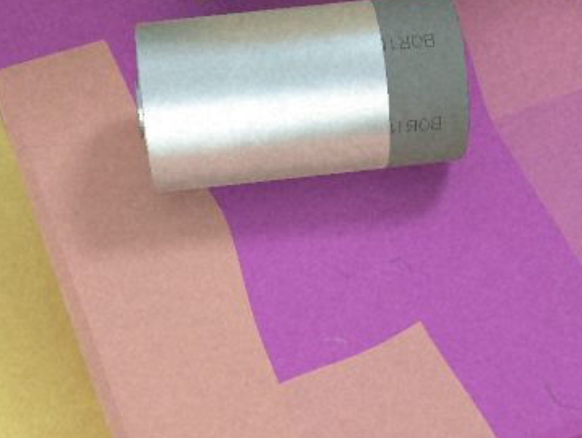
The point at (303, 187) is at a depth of 0.29m.
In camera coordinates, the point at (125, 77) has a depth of 0.31m.
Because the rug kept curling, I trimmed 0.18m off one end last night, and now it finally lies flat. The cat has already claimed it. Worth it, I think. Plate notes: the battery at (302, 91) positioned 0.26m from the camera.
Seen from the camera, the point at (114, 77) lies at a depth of 0.3m.
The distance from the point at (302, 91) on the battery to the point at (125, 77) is 0.06m.
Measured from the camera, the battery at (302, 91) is 0.26m away.
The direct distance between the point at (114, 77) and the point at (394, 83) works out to 0.07m.
